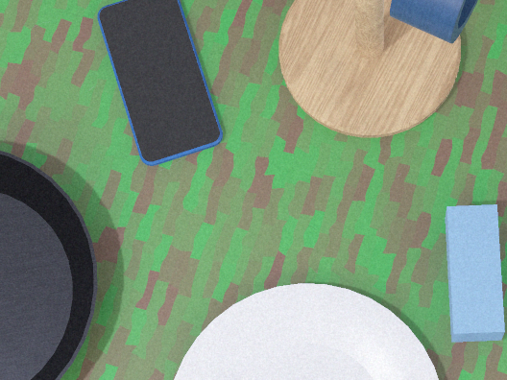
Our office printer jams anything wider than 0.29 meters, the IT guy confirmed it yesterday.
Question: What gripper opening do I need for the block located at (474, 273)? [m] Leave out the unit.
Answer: 0.04

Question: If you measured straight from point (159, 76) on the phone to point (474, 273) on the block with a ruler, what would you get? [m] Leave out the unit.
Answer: 0.32

